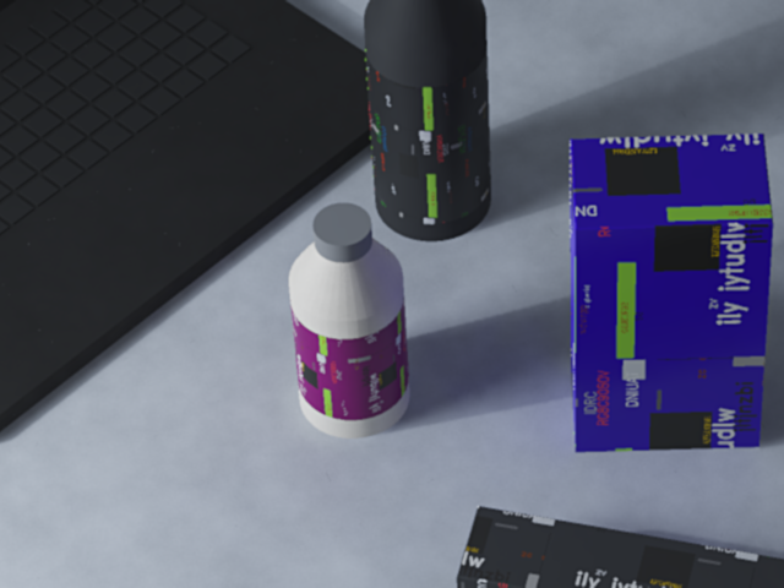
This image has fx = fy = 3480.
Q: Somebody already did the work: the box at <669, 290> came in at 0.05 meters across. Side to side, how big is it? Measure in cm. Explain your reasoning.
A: Real span = 5.0 cm, as given
Answer: 5.0 cm
